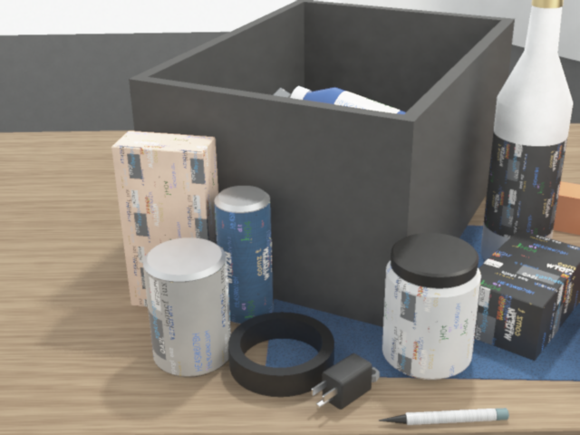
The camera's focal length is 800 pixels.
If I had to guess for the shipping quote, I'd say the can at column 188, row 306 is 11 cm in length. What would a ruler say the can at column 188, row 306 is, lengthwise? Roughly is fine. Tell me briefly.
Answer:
About 13 cm, I think.
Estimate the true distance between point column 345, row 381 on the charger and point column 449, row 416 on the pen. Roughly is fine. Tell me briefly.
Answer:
Roughly 9 cm in a straight line.
